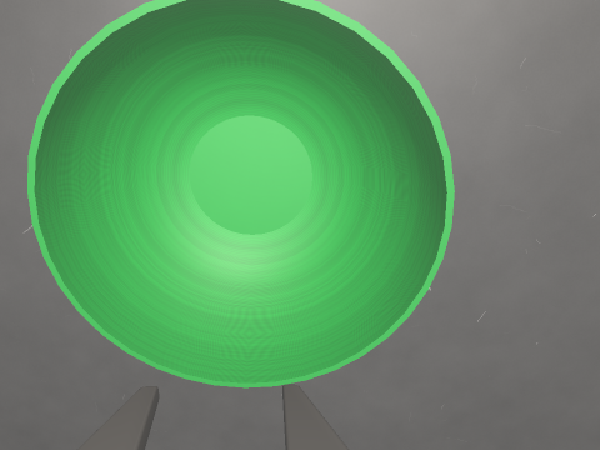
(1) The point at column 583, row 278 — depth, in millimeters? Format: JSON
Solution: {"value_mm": 282}
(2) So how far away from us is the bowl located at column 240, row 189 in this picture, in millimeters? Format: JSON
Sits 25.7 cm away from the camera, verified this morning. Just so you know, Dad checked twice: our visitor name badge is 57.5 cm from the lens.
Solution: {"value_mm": 257}
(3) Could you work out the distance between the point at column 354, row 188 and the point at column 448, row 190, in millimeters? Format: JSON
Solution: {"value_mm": 72}
